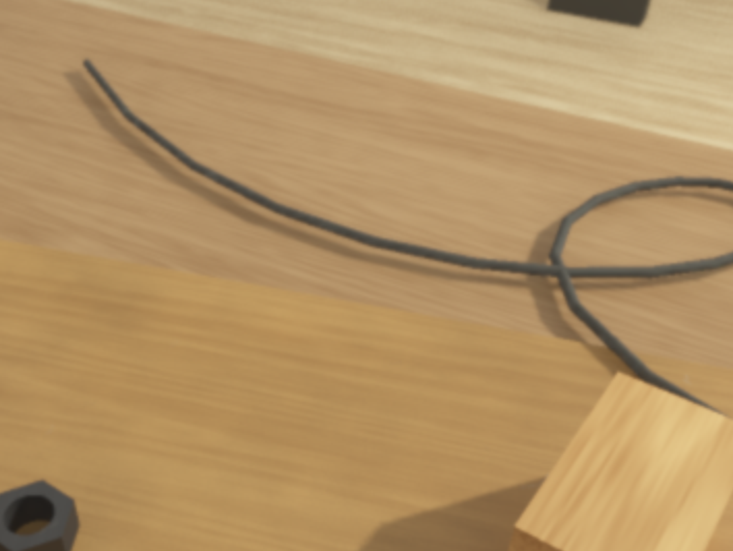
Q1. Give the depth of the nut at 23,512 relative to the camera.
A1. 8.7 inches

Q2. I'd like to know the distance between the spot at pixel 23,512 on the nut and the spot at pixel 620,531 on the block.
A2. 5.5 inches

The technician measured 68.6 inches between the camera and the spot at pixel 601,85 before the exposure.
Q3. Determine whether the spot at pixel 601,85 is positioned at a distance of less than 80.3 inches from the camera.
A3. Yes

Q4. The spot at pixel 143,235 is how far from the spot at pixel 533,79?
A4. 60.3 inches

